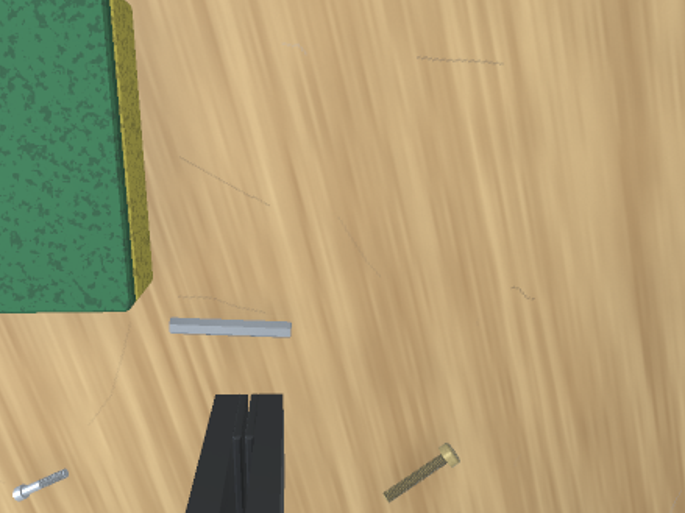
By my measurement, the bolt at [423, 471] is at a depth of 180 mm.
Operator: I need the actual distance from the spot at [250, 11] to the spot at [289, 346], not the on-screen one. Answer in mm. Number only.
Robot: 97
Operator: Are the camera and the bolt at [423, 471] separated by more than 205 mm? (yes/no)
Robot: No
